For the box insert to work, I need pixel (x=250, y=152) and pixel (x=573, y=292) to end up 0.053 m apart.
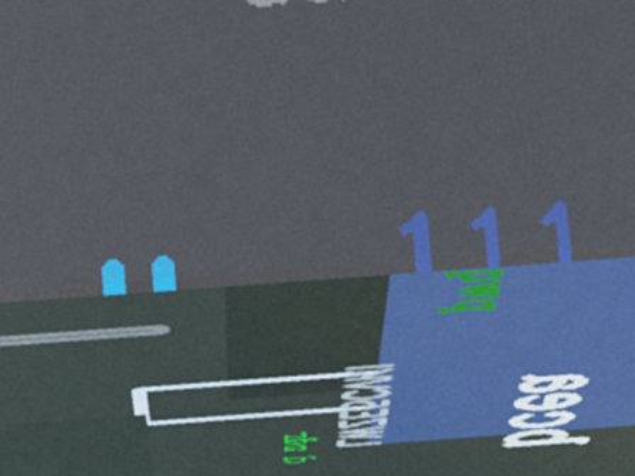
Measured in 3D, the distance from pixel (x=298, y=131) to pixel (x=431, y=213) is 0.013 m.
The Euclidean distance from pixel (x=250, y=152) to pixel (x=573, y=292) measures 0.031 m.
